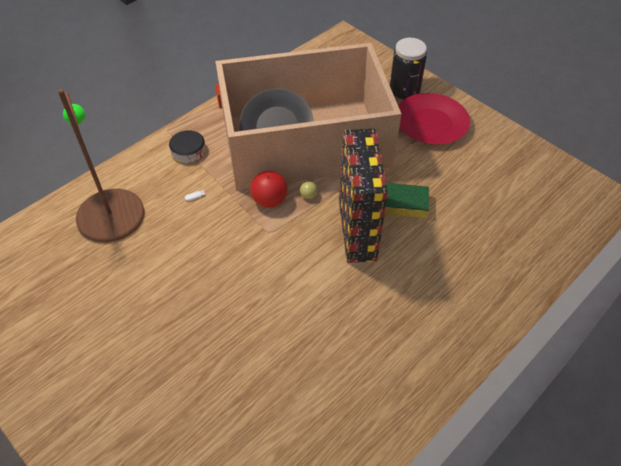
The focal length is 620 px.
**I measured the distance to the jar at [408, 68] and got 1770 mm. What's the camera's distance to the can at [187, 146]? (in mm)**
1689

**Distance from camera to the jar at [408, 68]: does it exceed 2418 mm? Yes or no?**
No

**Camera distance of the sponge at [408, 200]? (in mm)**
1584

